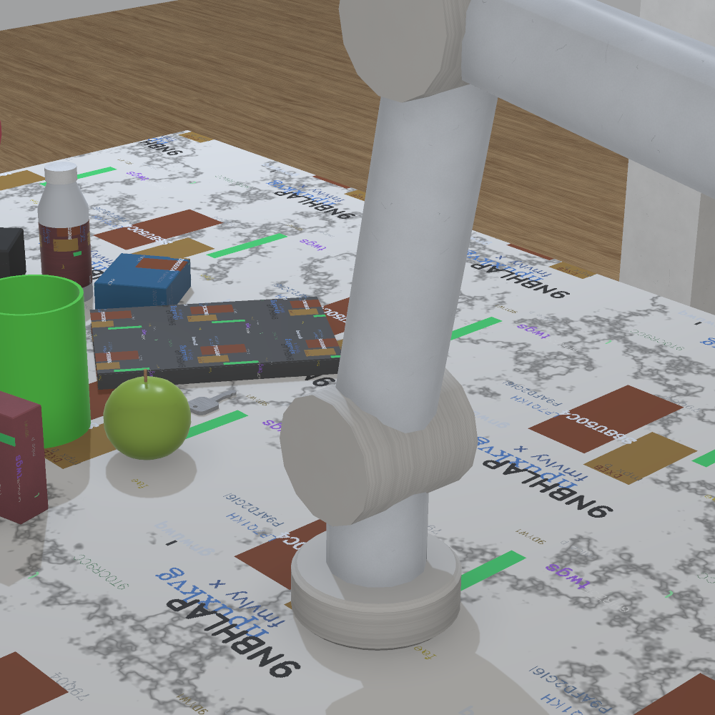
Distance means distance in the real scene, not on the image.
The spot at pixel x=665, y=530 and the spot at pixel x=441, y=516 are 16.4 cm apart.
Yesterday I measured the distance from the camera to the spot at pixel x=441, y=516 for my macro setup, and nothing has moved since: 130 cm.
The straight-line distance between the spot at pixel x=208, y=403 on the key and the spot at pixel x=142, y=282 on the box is 22.9 cm.
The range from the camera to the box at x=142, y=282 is 165.2 cm.
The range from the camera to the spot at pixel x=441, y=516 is 130 cm.
